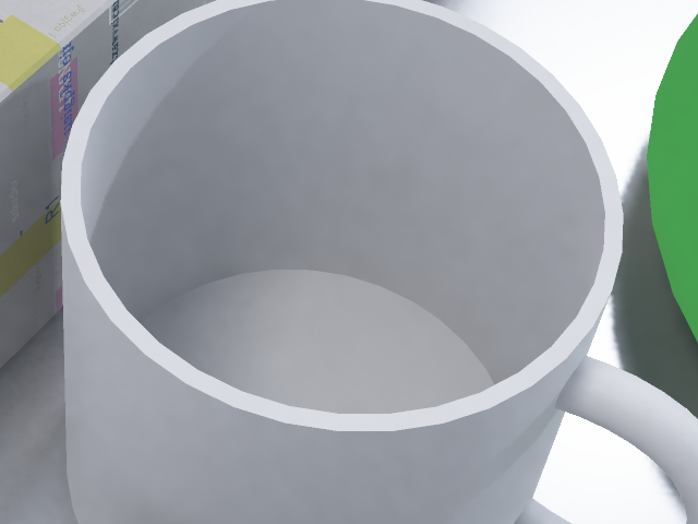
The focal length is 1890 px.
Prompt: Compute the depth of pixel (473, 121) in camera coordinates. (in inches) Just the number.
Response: 13.5

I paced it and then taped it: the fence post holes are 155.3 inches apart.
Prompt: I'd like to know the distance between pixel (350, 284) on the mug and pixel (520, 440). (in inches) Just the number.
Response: 3.8

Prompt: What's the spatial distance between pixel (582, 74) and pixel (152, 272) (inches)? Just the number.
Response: 4.9

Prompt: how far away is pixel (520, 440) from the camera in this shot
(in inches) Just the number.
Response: 11.9

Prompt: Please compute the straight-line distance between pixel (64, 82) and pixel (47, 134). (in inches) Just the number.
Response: 0.4

